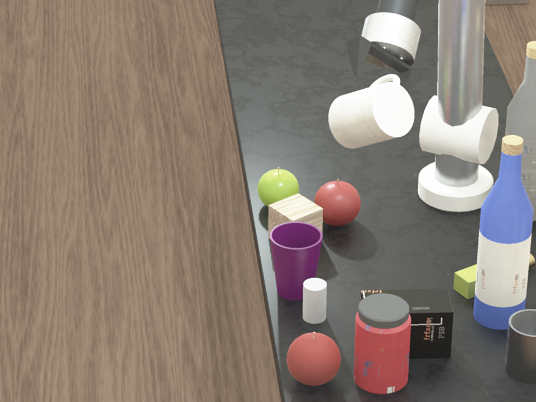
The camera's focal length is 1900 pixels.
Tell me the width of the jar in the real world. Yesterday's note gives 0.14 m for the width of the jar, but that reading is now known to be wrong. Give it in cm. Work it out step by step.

Depth ≈ 266.9 cm
Endpoints: (354, 342), (409, 345)
Apparent span = √((409 − 354)² + (345 − 342)²) = 55 px
True span = depth × apparent span ÷ focal length = 266.9 × 55 ÷ 1900 = 7.7 cm
